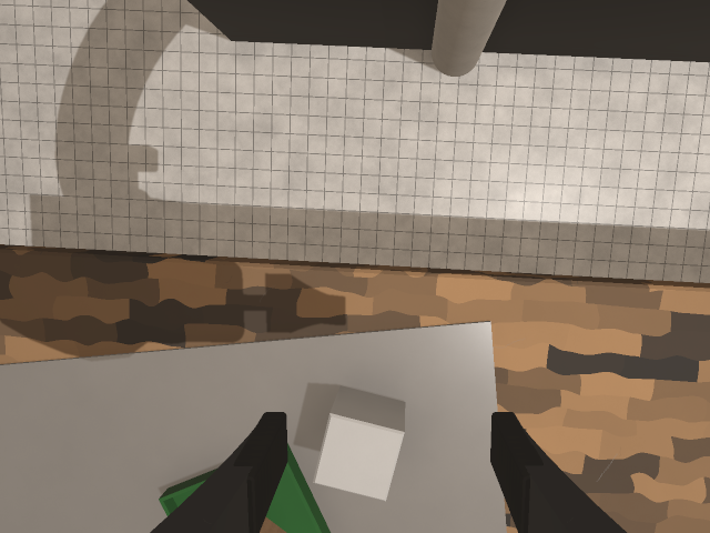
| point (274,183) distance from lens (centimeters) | 93.3 |
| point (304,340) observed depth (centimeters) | 29.4 |
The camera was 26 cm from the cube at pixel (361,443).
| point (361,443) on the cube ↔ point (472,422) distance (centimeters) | 7.9 |
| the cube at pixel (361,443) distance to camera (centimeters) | 26 |
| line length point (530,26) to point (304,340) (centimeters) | 68.5 |
